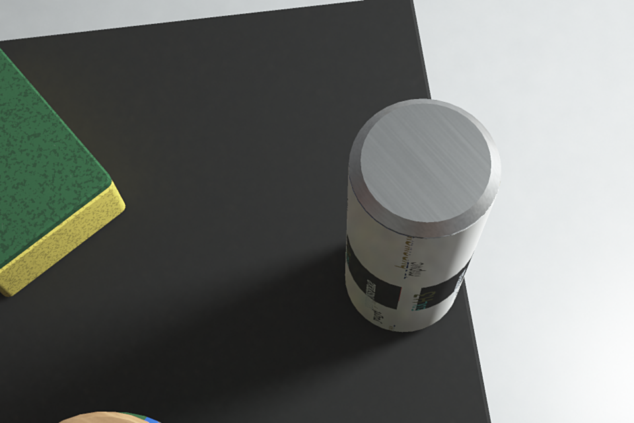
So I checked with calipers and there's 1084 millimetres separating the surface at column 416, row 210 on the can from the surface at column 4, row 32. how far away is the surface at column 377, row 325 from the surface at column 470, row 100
850 millimetres
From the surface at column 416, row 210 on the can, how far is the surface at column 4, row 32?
1084 millimetres
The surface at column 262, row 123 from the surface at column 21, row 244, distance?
119 millimetres
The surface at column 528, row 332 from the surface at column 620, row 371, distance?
108 millimetres
